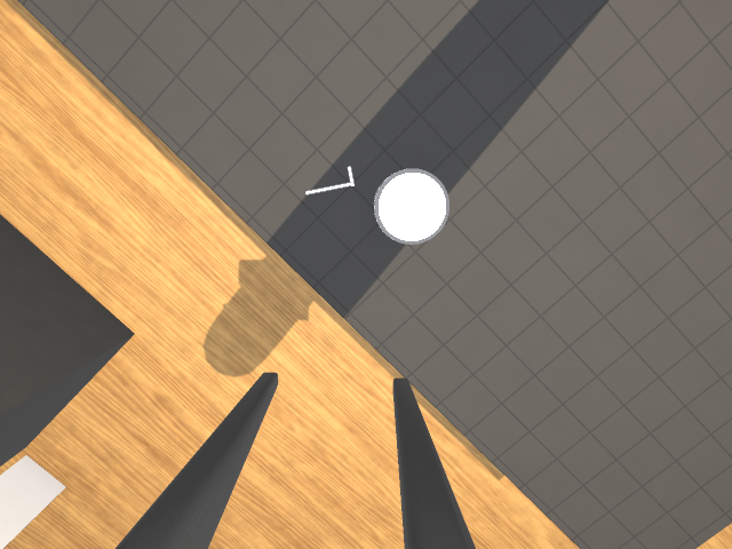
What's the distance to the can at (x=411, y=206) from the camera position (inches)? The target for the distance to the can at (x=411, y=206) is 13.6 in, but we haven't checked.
16.5 in
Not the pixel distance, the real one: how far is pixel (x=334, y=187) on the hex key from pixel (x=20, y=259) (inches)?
47.3 in
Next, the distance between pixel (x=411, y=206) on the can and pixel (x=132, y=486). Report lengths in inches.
62.8 in
